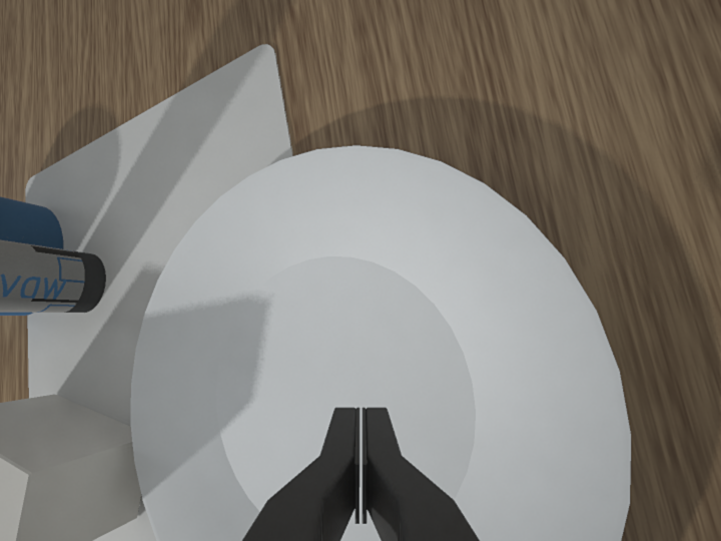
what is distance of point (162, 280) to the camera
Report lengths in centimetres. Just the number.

23.6

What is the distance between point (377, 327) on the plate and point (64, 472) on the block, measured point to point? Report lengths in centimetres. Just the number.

18

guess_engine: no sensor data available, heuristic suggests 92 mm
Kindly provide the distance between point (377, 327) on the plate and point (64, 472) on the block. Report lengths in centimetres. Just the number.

18

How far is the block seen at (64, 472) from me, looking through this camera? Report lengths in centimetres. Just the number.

20.2

